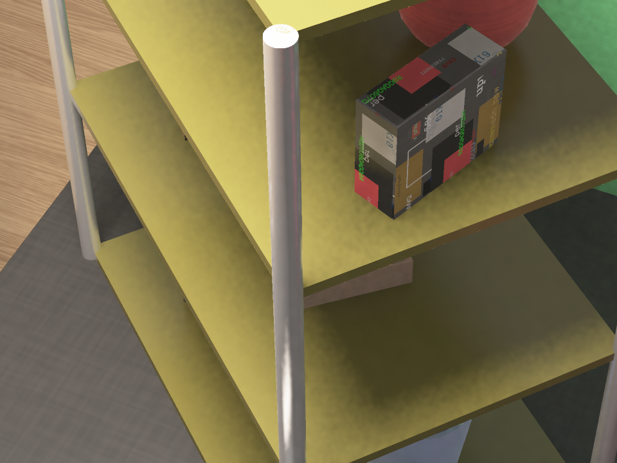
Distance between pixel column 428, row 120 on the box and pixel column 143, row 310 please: 50.6 centimetres
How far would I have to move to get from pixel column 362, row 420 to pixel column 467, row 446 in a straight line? 22.1 centimetres
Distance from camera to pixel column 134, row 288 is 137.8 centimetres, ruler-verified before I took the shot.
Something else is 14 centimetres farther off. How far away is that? 151.8 centimetres
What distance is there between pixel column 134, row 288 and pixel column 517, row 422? 31.8 centimetres
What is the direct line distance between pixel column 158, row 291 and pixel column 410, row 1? 61.9 centimetres
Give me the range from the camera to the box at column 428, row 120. 90.9 centimetres
